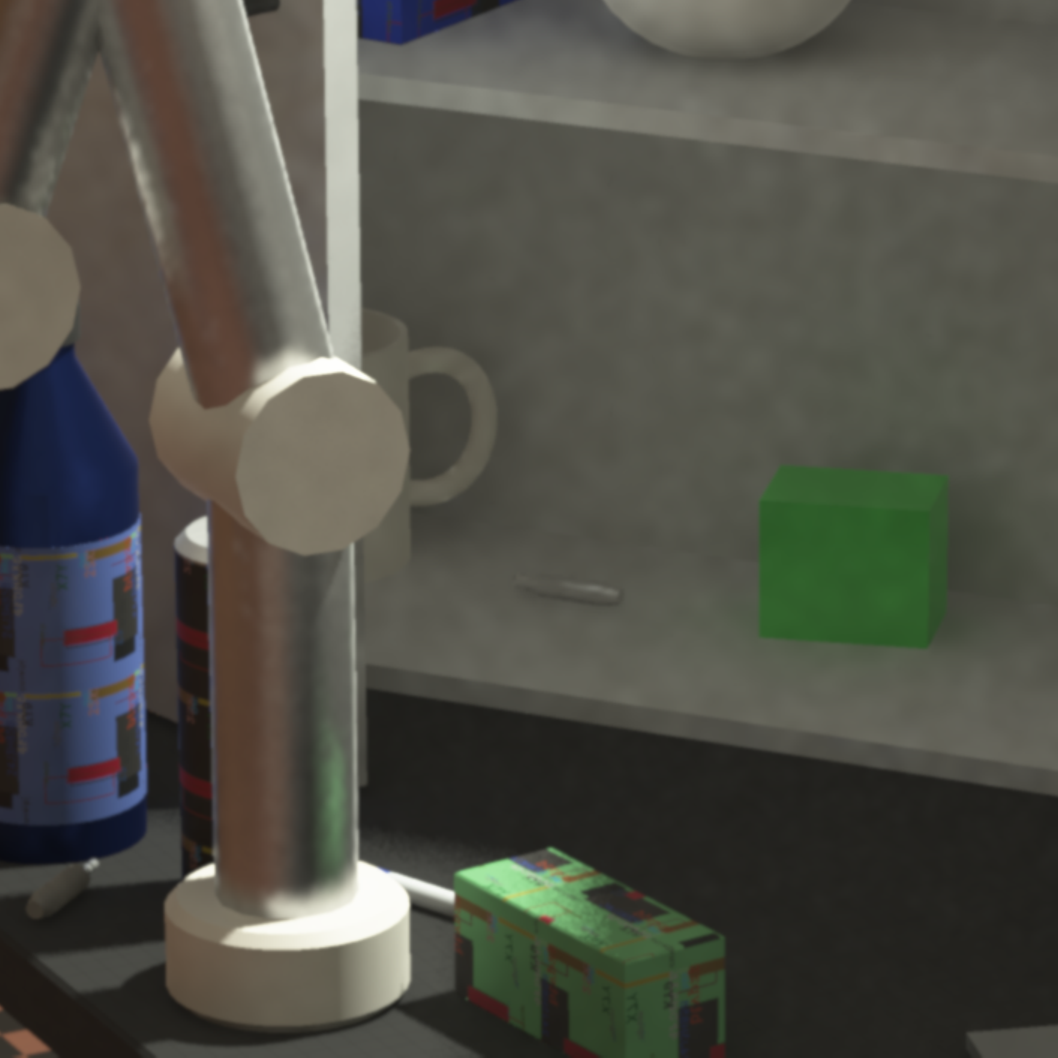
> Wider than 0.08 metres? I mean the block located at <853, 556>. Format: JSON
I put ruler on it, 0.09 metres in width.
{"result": true}
